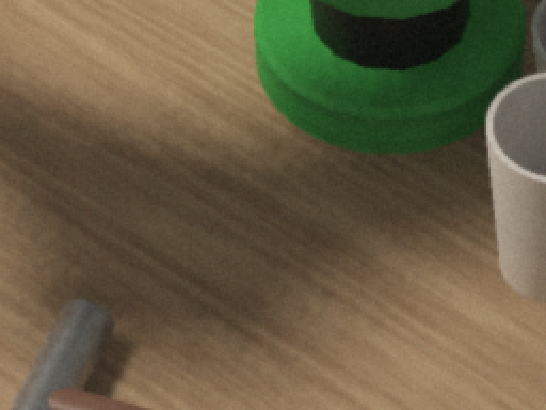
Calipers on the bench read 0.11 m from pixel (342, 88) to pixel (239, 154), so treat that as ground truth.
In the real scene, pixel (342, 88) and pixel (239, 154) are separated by 0.11 m, point to point.
